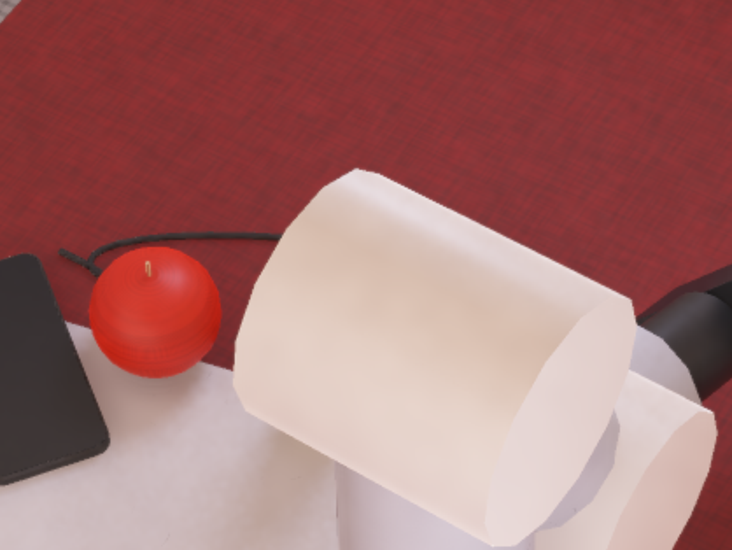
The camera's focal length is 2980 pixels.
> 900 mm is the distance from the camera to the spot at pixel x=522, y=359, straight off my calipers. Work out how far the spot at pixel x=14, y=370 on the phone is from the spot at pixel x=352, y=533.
~389 mm
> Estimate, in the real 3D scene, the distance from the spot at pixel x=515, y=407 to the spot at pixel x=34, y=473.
~467 mm
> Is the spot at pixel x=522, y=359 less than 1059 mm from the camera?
yes
